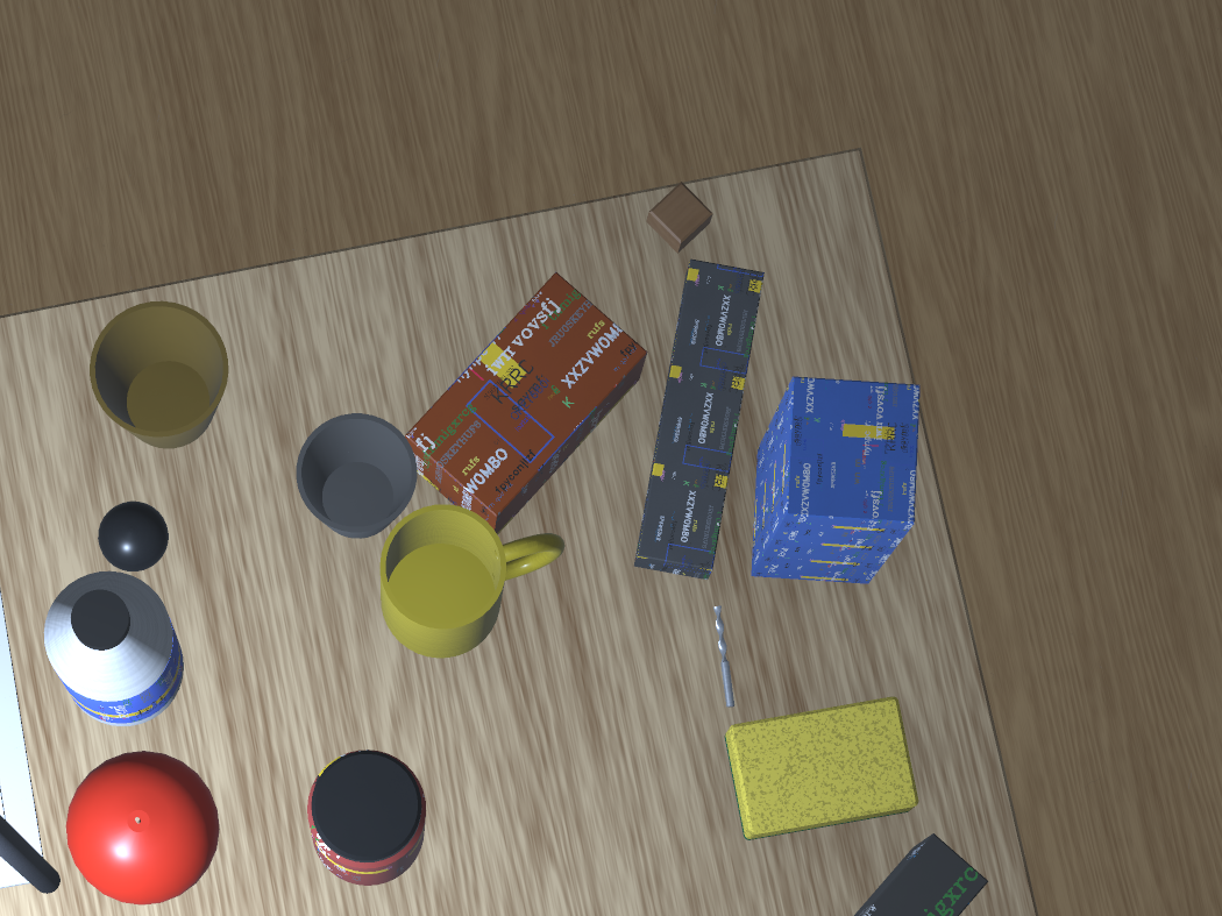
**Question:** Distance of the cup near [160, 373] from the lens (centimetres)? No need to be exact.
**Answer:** 223 cm

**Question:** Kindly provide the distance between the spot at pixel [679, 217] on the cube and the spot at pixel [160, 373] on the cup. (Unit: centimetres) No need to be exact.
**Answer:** 31 cm

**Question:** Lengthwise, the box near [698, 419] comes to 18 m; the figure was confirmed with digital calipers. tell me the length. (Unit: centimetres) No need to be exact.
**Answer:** It looks closer to 18 cm, so I'd double-check that 18 m.

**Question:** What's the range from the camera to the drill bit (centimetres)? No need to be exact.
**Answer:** 221 cm

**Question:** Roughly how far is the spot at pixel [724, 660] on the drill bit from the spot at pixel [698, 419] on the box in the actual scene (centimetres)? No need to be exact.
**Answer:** 14 cm

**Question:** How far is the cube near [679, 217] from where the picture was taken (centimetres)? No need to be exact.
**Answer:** 223 cm

